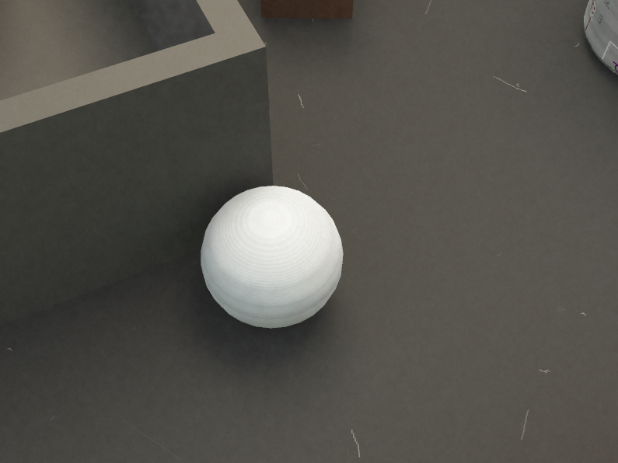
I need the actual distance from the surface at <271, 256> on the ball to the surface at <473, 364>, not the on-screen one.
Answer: Around 0.069 m, point to point.
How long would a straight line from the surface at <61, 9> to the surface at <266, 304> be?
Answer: Approximately 0.164 m.
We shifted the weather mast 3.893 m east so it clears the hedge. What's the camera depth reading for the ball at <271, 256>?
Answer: 0.192 m, roughly.
